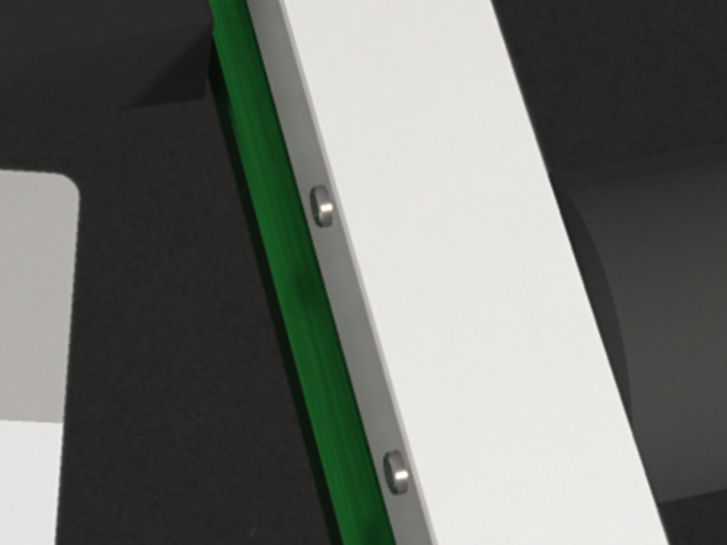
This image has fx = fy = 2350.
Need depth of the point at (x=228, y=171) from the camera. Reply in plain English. It's 139cm away.
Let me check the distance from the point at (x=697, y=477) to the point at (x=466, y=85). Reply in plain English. Straight line: 5.4cm.
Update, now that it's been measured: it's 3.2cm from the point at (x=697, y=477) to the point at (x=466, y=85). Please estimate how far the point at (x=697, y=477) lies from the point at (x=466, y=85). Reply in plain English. It comes to 3.2cm.
